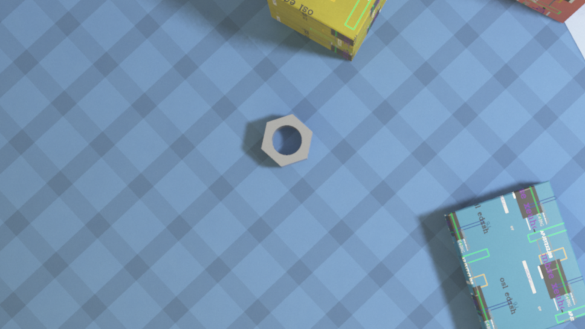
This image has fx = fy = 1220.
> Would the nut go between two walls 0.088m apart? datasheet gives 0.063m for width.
yes
